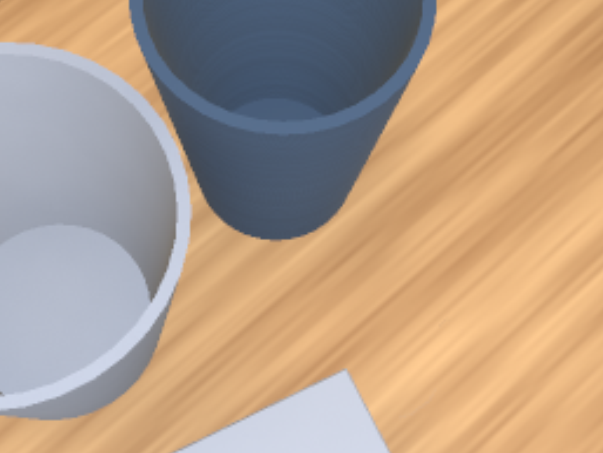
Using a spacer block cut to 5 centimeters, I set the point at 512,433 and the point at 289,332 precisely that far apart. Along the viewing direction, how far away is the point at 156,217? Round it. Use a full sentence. The camera sees the point at 156,217 at a depth of 21 centimeters.
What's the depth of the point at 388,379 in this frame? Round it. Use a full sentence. The camera is separated from the point at 388,379 by 23 centimeters.
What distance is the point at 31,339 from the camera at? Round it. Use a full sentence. The distance from the camera to the point at 31,339 is 23 centimeters.
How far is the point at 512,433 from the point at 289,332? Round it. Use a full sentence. As the crow flies, the point at 512,433 to the point at 289,332 is 5 centimeters.
